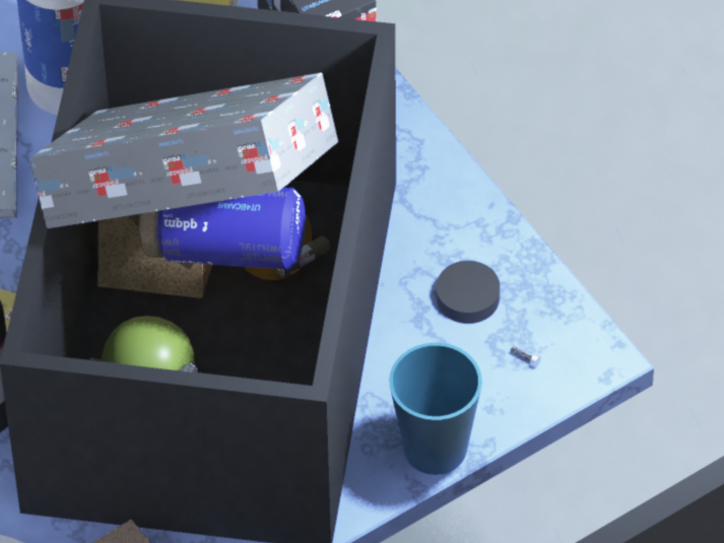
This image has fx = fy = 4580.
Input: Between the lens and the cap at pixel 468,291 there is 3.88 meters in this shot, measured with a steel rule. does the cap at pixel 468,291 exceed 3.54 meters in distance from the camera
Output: Yep.
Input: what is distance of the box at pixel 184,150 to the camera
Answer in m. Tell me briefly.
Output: Depth: 3.6 meters.
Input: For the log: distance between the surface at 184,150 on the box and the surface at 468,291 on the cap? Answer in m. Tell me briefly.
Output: I get 0.38 meters.
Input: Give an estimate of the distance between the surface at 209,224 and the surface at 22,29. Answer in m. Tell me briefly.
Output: 0.35 meters
